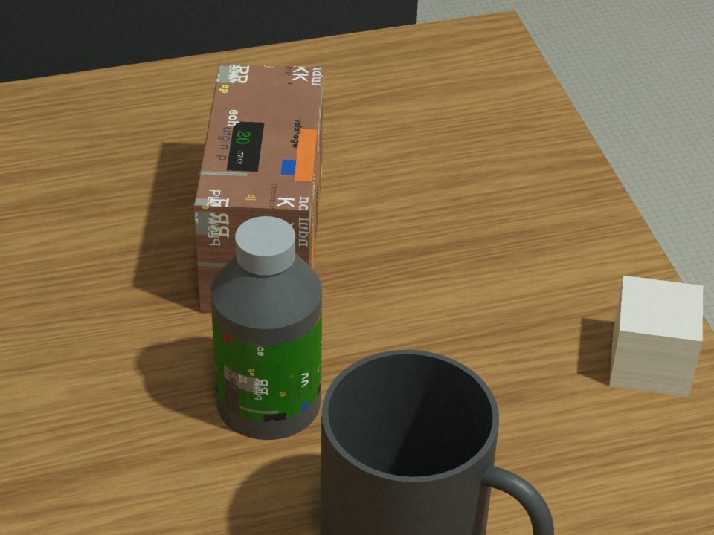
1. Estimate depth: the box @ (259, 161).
Approximately 919 millimeters.
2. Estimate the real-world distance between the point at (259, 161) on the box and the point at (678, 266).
Approximately 1179 millimeters.
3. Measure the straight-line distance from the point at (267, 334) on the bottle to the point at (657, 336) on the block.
Approximately 215 millimeters.
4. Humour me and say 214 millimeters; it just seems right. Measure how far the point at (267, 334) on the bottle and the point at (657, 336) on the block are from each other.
Approximately 215 millimeters.
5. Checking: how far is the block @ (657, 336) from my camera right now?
Approximately 880 millimeters.
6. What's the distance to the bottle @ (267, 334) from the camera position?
Approximately 822 millimeters.
